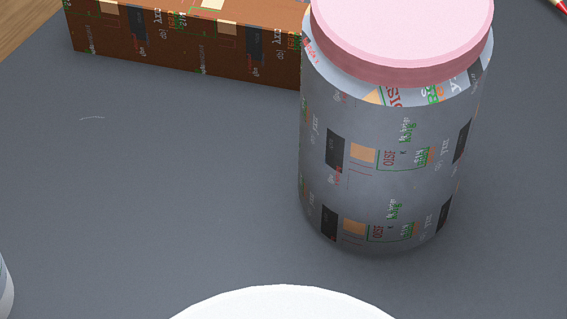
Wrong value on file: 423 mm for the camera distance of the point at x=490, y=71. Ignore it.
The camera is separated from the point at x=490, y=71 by 514 mm.
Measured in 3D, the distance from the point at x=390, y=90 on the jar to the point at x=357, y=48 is 21 mm.
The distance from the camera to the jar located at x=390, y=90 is 359 mm.
